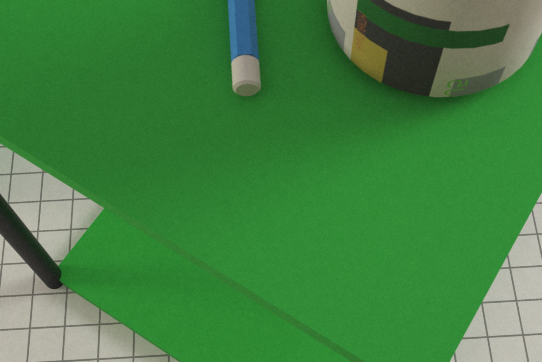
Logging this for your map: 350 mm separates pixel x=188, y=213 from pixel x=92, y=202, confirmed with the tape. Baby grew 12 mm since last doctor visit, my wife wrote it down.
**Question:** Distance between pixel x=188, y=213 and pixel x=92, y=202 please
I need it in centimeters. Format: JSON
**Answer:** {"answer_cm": 35}

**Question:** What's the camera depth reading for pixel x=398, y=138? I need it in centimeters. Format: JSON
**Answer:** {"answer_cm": 30.4}

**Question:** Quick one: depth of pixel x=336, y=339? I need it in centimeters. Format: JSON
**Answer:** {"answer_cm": 27}

